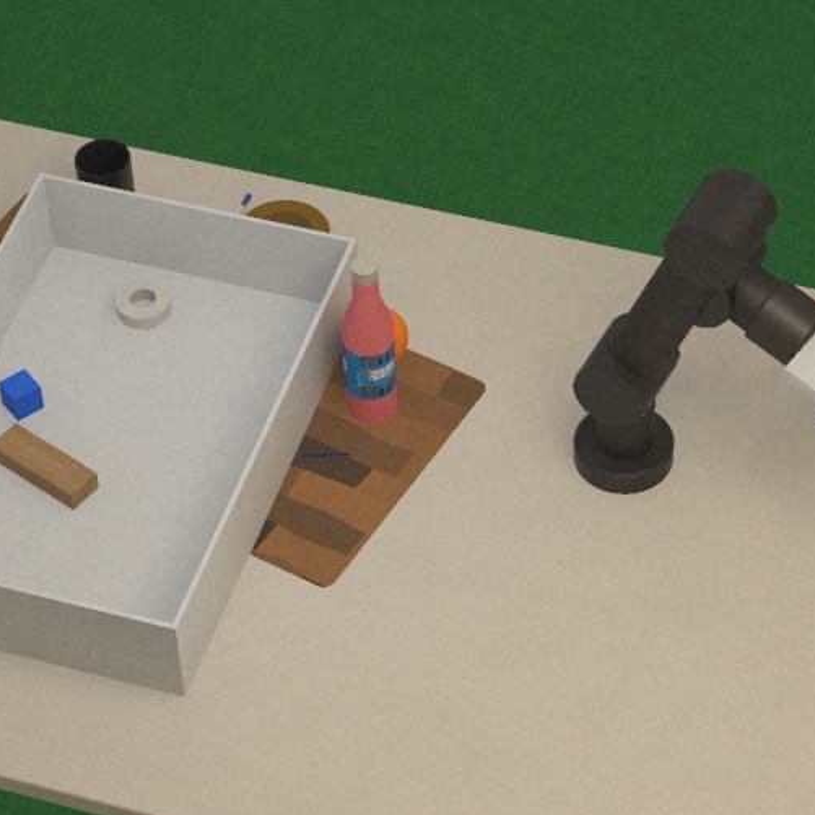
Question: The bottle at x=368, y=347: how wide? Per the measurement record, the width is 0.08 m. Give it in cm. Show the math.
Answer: Real size = 8.0 cm (given)
There's nothing to calculate: the width is 8.0 cm.
